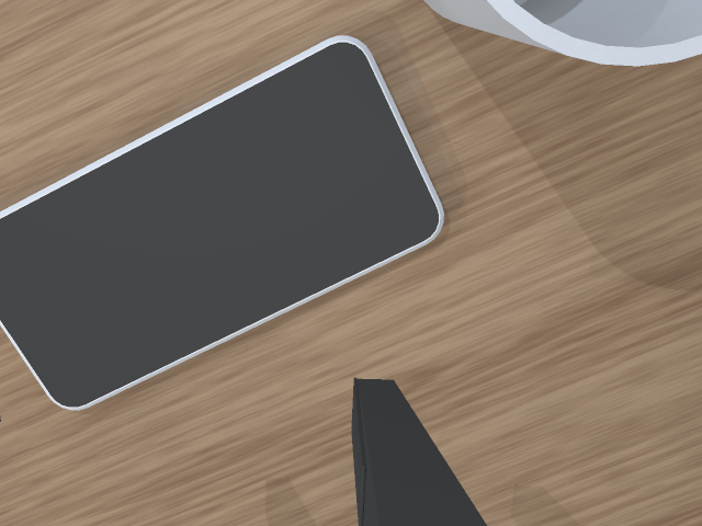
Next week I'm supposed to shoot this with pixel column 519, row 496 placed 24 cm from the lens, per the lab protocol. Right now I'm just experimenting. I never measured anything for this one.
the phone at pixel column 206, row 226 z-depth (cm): 23.4
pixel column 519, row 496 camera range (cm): 27.8
